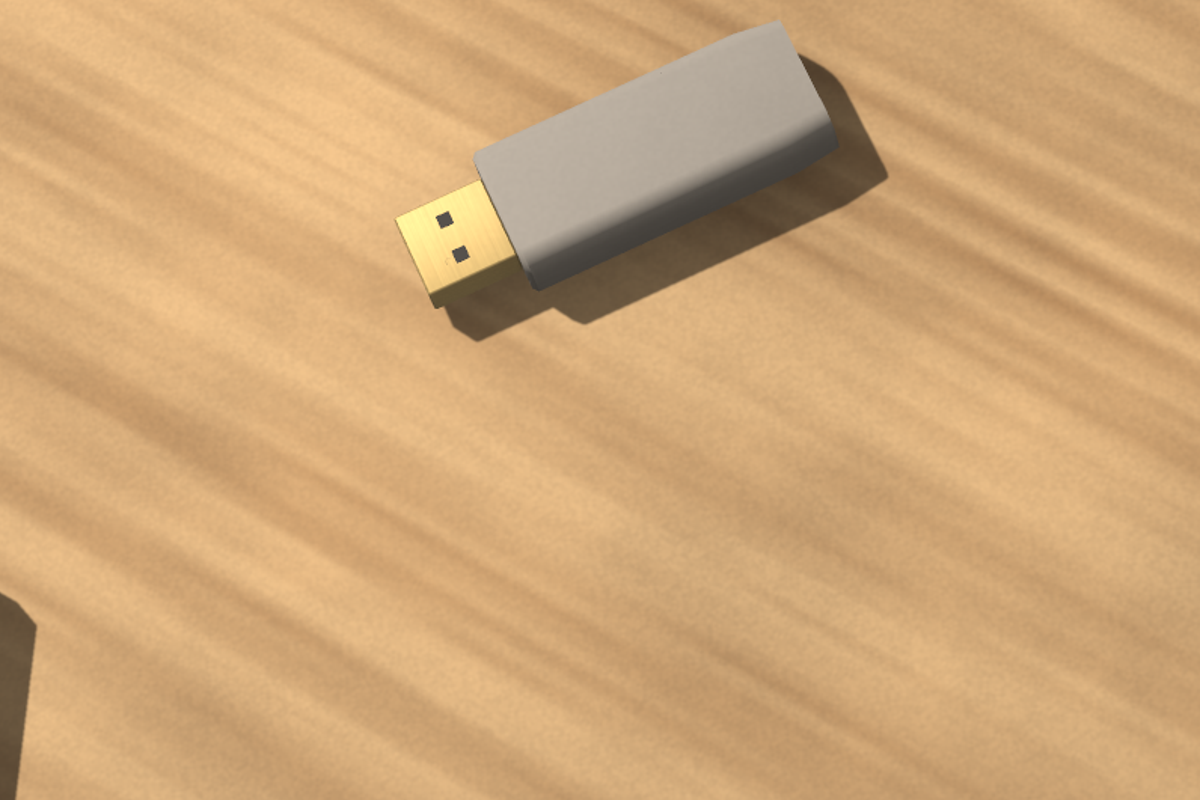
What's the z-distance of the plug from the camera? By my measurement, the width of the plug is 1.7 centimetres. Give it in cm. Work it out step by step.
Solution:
Actual size = 1.7 cm, as given
Edges: (582, 104), (645, 241)
Size in pixels = sqrt((645 - 582)**2 + (241 - 104)**2) = 151 px
Focal length ~ 5690 px
Depth = focal length * actual size / size in pixels = 5690 * 1.7 / 151 = 64.1 cm
